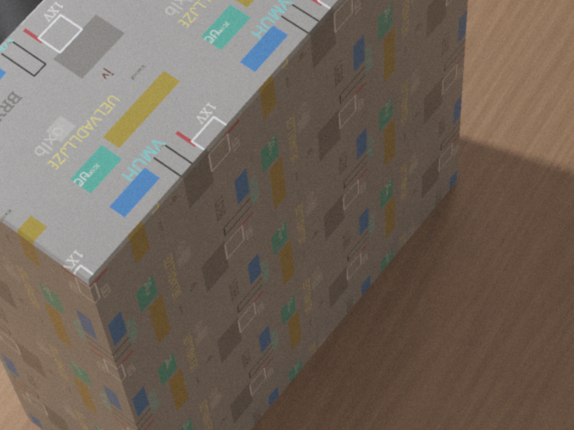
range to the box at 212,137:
469 millimetres
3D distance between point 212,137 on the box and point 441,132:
168 millimetres
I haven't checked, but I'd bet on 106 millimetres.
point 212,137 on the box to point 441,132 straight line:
168 millimetres
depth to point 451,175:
661 millimetres
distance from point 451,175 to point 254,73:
197 millimetres
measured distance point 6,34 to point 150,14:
70 millimetres
